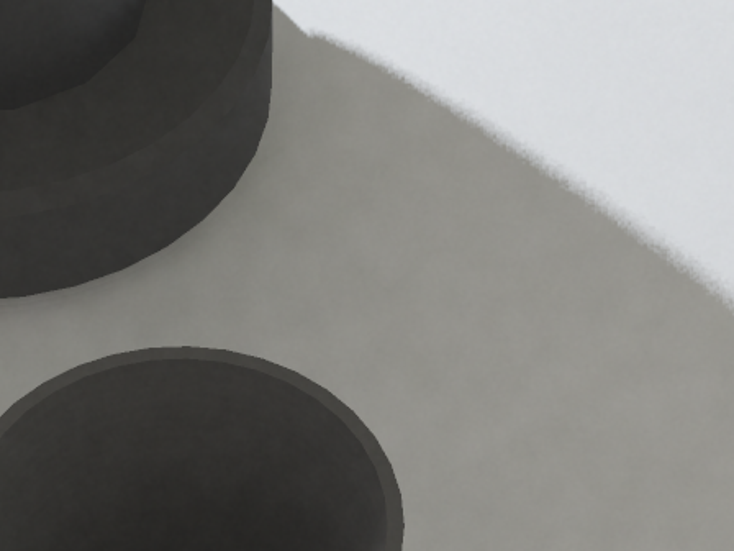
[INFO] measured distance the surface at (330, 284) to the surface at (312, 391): 5.6 in.
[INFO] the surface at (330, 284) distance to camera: 28.2 in.
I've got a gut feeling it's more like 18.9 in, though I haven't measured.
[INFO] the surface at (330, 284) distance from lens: 28.2 in.
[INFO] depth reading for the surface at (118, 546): 24 in.
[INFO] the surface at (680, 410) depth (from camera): 27.4 in.
